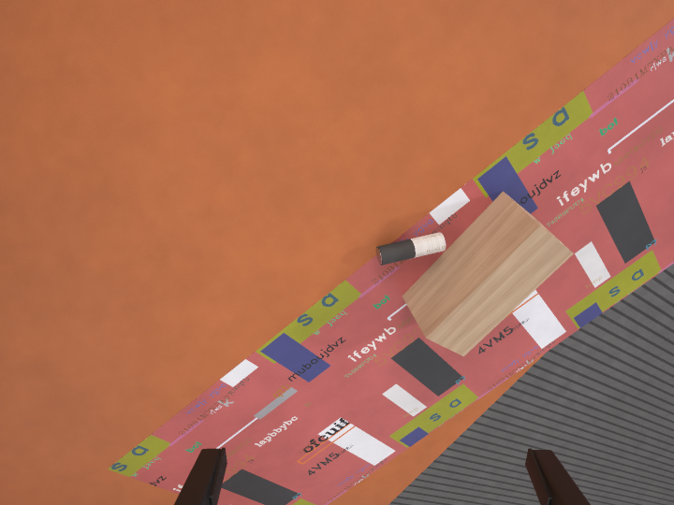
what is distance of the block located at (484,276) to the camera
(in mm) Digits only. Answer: 374
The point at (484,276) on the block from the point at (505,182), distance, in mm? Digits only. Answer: 73
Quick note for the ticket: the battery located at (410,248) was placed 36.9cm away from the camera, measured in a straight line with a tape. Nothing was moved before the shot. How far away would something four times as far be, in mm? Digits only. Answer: 1476
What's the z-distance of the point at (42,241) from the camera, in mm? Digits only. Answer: 307
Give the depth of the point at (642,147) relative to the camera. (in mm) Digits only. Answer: 389
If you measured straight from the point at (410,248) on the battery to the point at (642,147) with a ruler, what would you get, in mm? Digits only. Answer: 189
